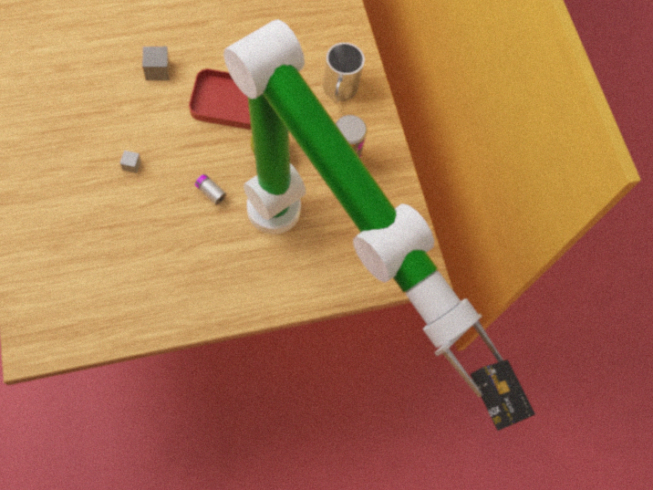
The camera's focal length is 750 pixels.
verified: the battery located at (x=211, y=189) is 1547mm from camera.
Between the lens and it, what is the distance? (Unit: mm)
1547mm
